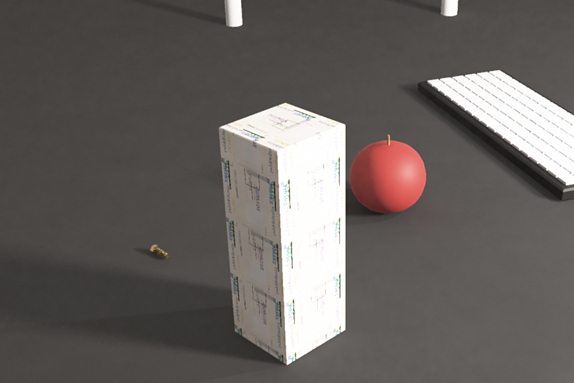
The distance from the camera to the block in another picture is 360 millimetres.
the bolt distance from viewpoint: 844 millimetres
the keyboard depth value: 1037 millimetres
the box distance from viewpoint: 632 millimetres
